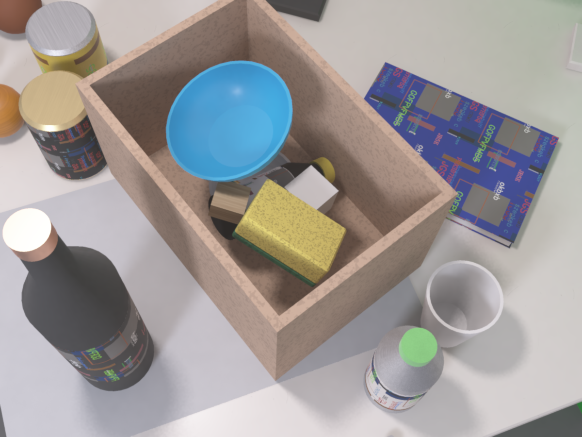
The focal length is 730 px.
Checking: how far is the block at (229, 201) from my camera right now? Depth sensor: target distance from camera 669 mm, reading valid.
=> 669 mm.
